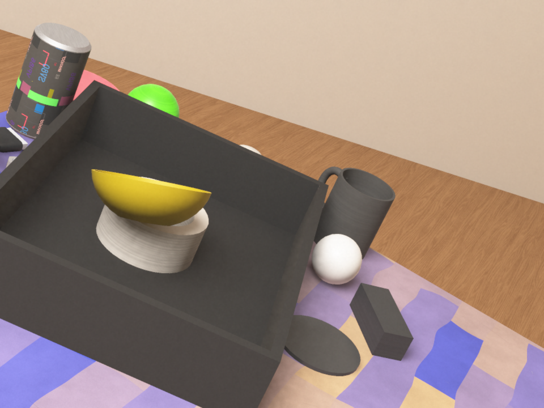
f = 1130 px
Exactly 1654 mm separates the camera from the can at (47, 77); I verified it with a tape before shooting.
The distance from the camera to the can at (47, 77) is 1654 mm.
